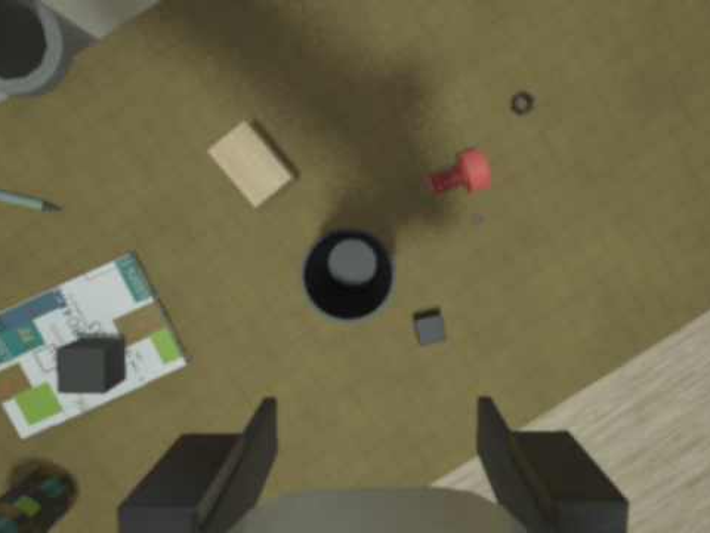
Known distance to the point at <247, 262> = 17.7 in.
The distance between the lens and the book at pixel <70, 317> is 17.5 in.
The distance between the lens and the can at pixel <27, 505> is 16.4 in.
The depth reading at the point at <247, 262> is 17.7 in.
